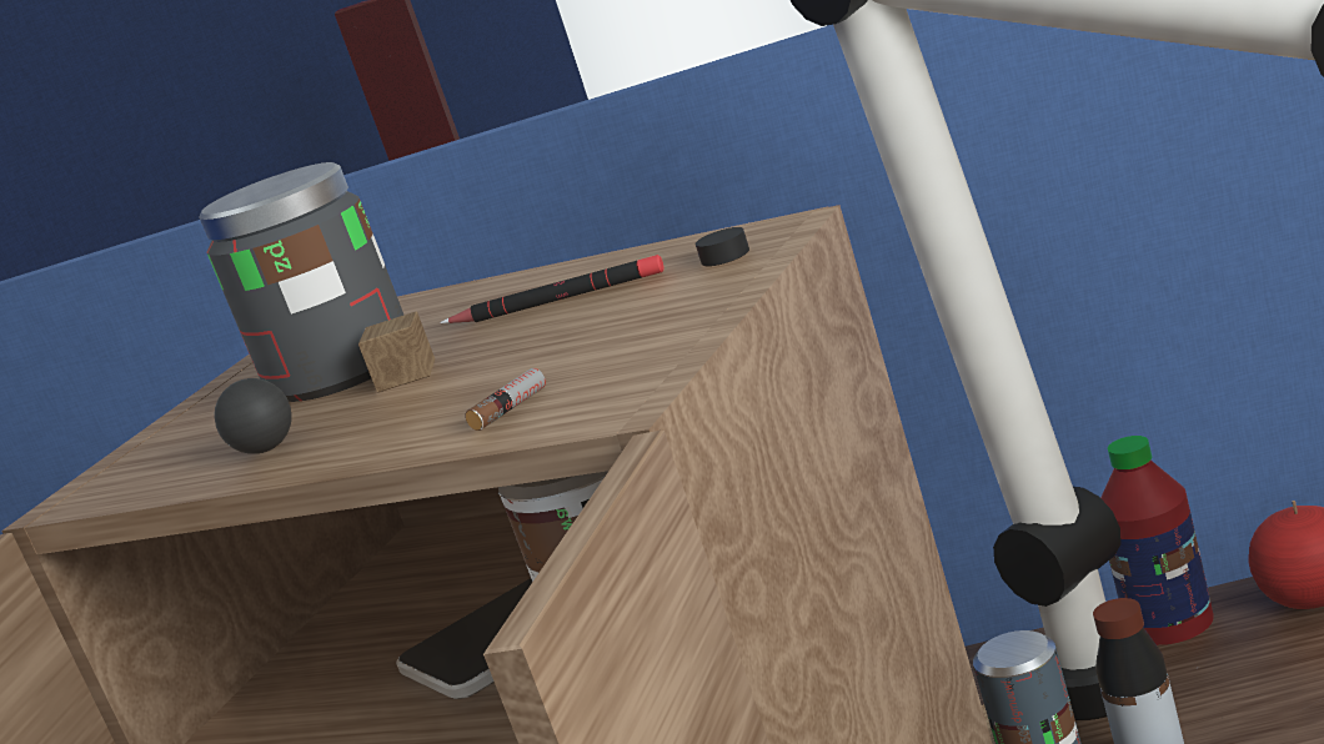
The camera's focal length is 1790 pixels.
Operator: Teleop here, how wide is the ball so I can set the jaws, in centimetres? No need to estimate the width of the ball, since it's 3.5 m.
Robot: That 3.5 m doesn't fit this picture. I'd estimate 3.5 cm.
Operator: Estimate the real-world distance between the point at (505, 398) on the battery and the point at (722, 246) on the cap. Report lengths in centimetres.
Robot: 17.7 cm.
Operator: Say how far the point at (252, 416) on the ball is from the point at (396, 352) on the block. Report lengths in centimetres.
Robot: 8.5 cm.
